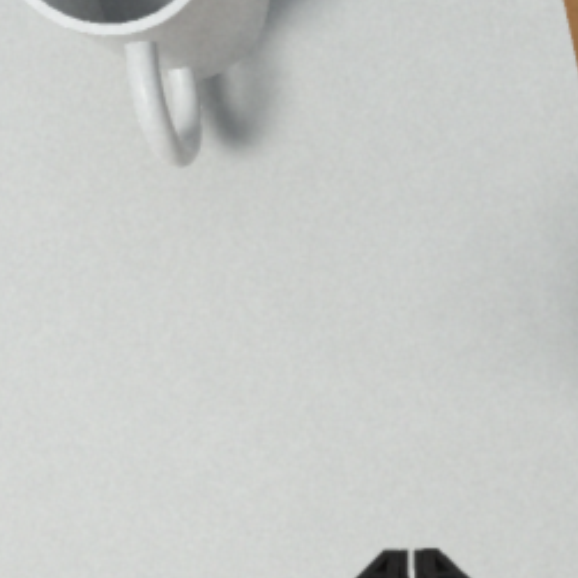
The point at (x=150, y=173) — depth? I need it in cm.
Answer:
35.6 centimetres.
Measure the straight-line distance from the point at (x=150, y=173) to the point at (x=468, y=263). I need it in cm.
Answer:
13.4 centimetres.
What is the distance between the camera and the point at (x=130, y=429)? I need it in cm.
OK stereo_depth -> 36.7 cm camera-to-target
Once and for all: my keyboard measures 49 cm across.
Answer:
36.7 centimetres.
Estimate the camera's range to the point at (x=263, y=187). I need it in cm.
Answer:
35 centimetres.
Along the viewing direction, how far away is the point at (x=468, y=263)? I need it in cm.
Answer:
34.2 centimetres.
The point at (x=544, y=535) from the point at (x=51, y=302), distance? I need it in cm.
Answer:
23 centimetres.
